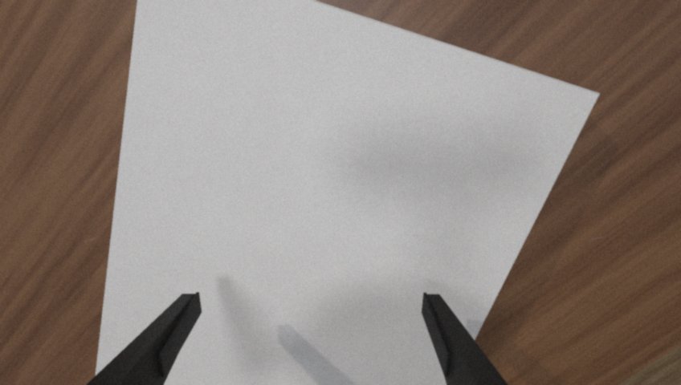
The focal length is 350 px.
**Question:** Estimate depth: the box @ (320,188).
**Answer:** Around 16.6 cm

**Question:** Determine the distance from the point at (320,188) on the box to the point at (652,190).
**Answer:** Around 17.3 cm

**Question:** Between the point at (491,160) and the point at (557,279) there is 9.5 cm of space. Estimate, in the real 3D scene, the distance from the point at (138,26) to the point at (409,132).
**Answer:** Around 12.3 cm

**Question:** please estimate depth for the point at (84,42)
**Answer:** Around 17.3 cm

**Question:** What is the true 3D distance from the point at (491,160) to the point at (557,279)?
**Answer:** 9.5 cm

